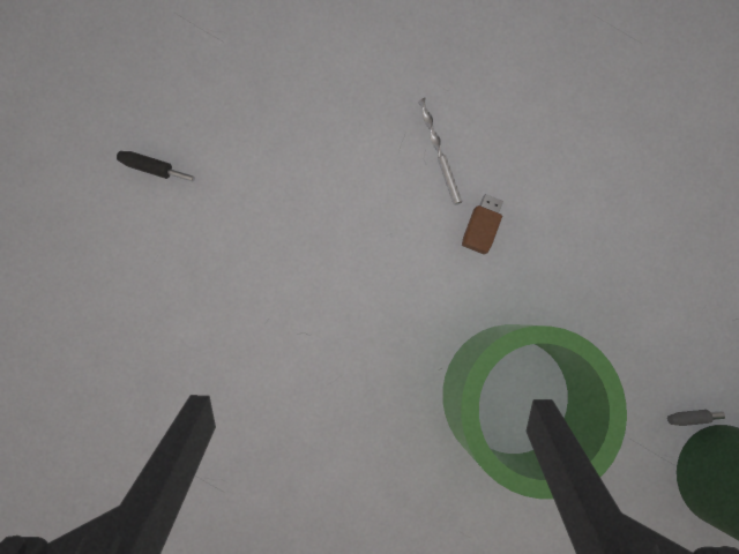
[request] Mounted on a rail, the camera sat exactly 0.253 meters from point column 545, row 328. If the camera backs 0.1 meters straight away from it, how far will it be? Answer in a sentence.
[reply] Going by the figure you gave, it's 0.353 meters.
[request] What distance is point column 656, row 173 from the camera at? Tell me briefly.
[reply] Depth: 0.316 meters.
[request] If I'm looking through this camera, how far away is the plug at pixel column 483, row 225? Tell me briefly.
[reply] Depth: 0.295 meters.
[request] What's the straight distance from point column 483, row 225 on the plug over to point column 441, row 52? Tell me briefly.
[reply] 0.132 meters
